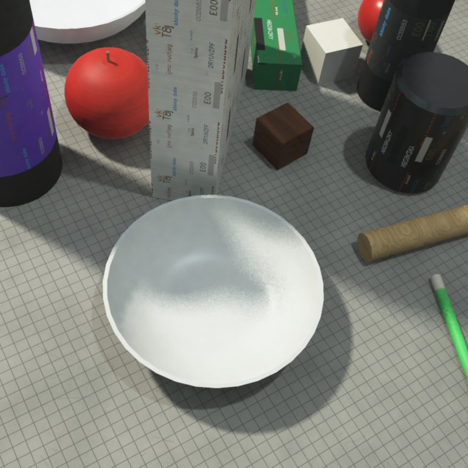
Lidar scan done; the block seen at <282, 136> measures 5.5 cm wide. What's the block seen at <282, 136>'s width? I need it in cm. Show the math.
Real span ≈ 5.5 cm (from the question)
There's nothing to calculate: the width is 5.5 cm.
